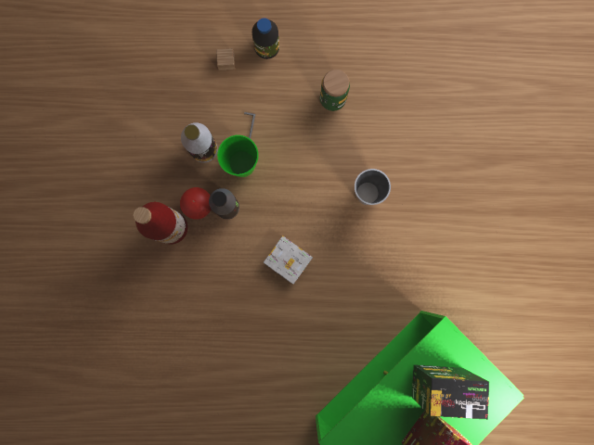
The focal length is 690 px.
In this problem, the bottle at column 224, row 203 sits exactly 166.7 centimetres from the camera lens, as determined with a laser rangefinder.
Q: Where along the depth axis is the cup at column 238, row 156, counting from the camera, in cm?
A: 187.2
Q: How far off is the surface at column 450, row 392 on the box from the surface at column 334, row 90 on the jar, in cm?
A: 80
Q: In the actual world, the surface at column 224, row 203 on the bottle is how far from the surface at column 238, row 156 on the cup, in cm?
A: 24.5
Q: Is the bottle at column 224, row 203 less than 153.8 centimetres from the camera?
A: No
